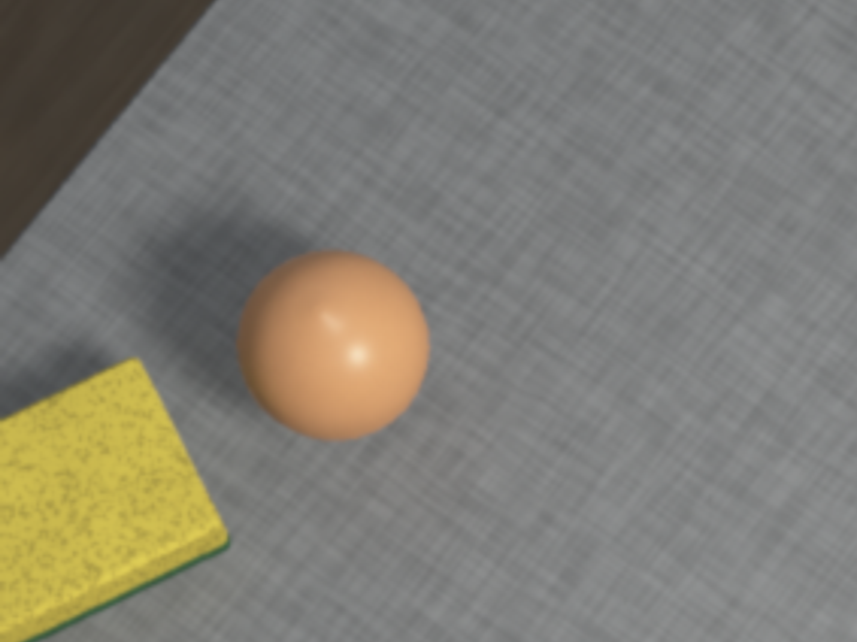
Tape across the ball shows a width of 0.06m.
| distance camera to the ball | 1.78m. |
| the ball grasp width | 0.06m. |
